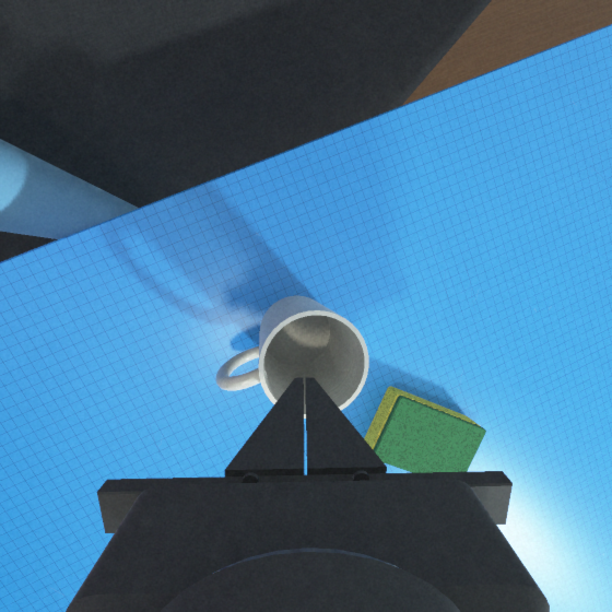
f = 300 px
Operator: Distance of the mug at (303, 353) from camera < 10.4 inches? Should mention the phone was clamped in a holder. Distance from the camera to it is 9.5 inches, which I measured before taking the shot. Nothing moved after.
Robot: yep
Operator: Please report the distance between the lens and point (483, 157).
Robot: 9.7 inches
